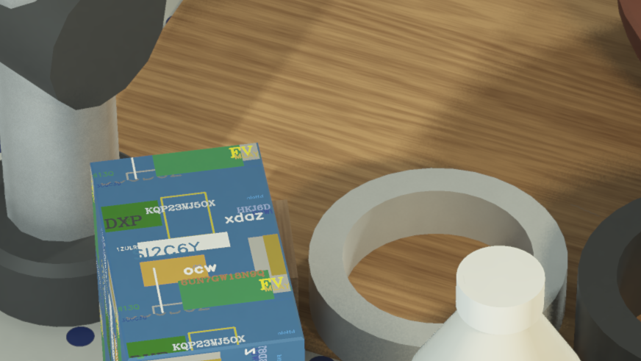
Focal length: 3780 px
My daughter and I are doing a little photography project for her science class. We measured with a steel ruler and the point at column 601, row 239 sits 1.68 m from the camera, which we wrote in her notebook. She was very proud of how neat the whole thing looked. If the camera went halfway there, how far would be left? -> 0.84 m.
